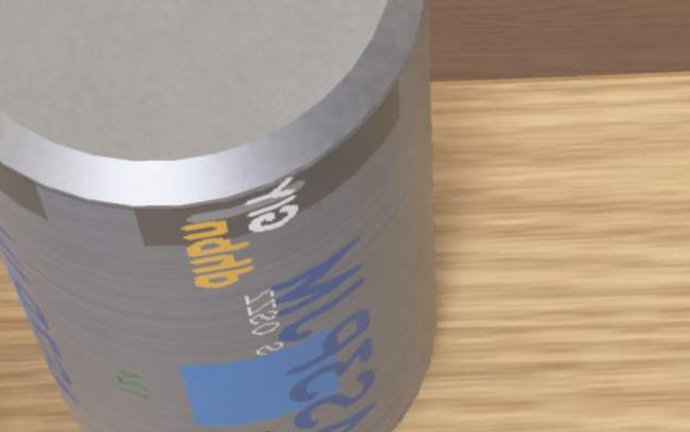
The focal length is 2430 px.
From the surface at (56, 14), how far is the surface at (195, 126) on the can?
2.4 cm.
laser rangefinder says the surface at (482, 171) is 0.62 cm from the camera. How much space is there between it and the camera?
Roughly 42.6 cm. The 0.62 cm figure must have the wrong number or unit.
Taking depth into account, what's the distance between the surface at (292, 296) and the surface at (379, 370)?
4.9 cm.
